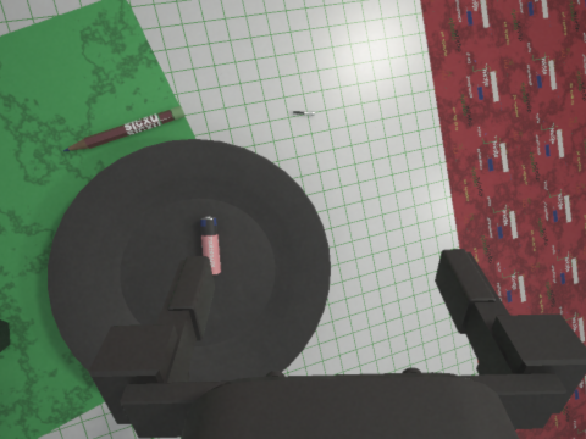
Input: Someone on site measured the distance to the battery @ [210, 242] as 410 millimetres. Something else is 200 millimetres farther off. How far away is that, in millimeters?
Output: 610 millimetres
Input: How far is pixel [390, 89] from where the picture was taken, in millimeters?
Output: 467 millimetres
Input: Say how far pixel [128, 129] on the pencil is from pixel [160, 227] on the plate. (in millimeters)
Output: 107 millimetres
